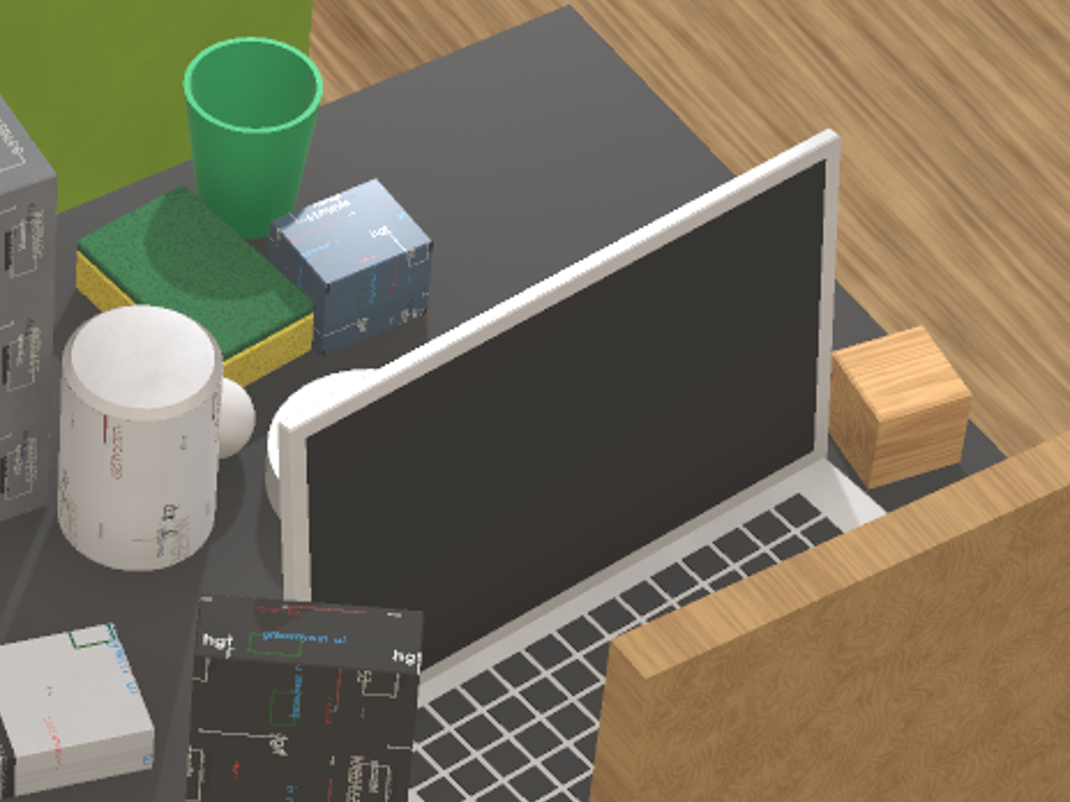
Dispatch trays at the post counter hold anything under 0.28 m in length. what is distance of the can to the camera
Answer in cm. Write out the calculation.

Actual size ≈ 12.5 cm
Edges: (132, 570), (146, 308)
Size in pixels = sqrt((146 - 132)^2 + (570 - 308)^2) = 262 px
Focal length ≈ 5990 px
Depth = focal length * actual size / size in pixels = 5990 * 12.5 / 262 = 285.8 cm
